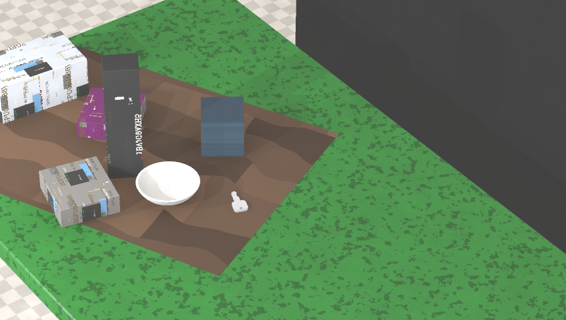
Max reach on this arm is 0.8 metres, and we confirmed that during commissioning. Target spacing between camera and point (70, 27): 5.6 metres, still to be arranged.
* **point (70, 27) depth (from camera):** 4.08 metres.
